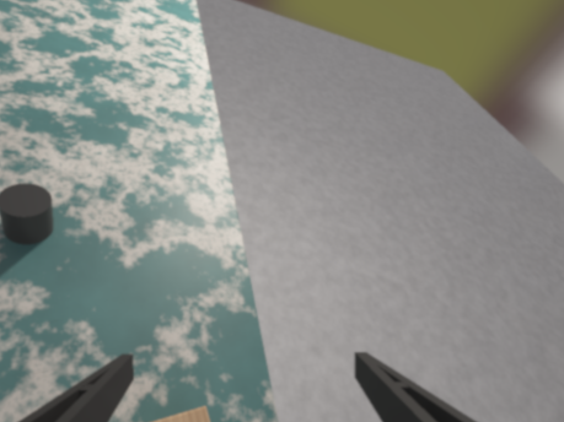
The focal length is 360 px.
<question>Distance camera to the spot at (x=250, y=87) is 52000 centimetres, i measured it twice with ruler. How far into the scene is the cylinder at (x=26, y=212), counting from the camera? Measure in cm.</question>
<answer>25.1 centimetres</answer>
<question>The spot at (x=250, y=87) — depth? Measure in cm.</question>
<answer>52000 centimetres can't be right. It looks like about 281.3 centimetres.</answer>
